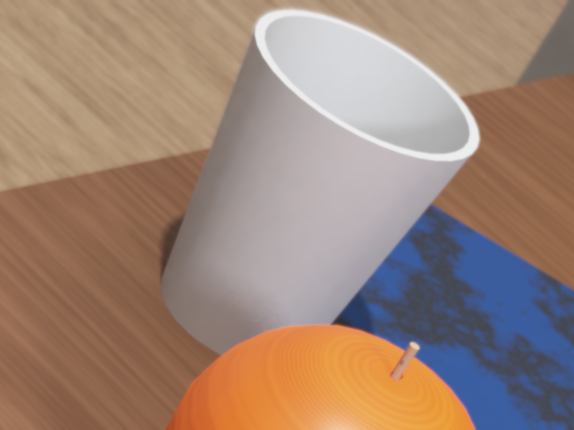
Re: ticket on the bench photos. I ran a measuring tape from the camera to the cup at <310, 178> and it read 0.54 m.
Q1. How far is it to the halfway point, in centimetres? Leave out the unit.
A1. 27

